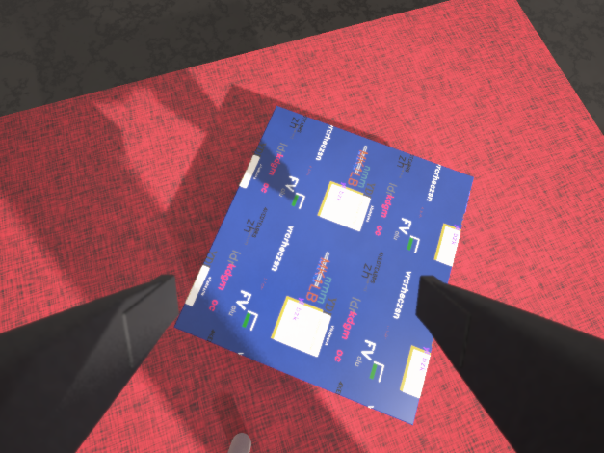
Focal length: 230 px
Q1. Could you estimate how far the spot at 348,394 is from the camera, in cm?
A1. 15 cm

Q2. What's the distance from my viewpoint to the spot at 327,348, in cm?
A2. 15.5 cm

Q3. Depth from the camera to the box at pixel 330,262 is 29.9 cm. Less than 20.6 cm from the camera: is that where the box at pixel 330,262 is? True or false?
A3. false

